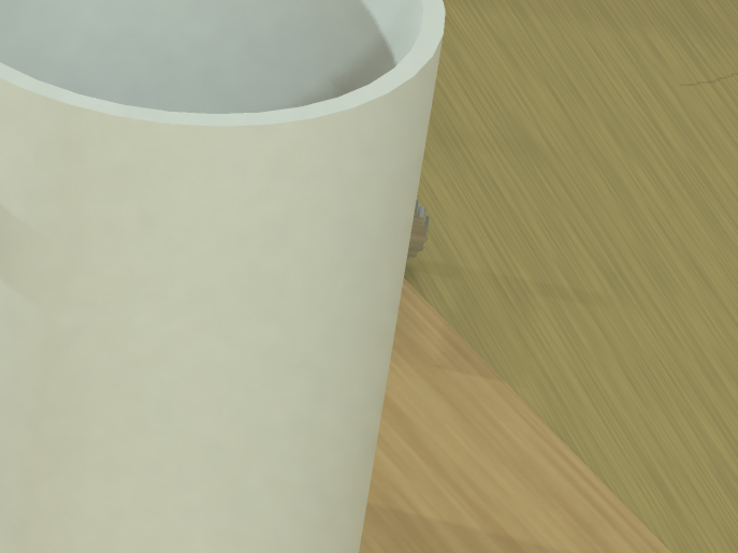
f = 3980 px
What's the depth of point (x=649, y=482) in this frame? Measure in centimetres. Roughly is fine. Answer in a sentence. It's roughly 63 centimeters from the lens.
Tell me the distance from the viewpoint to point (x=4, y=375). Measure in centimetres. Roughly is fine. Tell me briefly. Around 53 centimeters.
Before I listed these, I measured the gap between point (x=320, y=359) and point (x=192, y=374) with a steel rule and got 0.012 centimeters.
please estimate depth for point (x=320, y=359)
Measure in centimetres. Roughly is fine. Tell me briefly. About 53 centimeters.
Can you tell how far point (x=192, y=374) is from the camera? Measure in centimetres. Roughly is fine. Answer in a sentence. Its depth is about 52 centimeters.
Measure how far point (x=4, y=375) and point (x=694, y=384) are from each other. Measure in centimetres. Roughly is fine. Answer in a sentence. They're about 16 centimeters apart.
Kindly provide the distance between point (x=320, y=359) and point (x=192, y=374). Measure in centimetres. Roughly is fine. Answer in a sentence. That 0.012 centimeters doesn't fit this picture. I'd estimate 2 centimeters.
